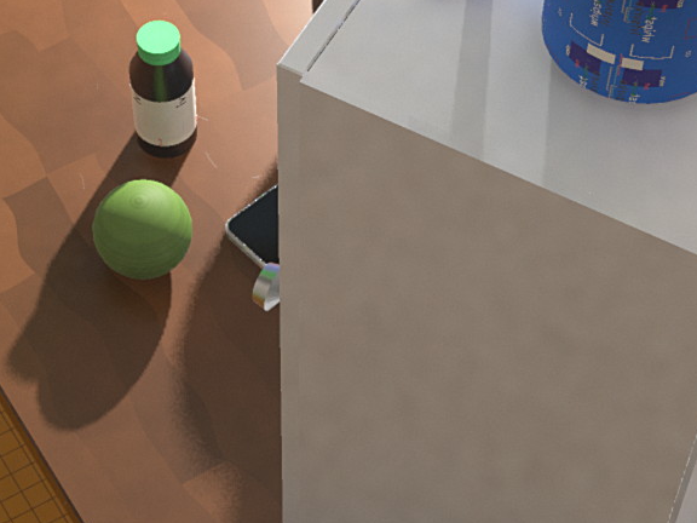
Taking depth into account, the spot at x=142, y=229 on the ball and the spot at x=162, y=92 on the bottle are 4.4 inches apart.
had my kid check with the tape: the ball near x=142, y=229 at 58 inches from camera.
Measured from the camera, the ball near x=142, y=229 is 58 inches away.
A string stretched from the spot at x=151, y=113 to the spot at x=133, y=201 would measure 4 inches.
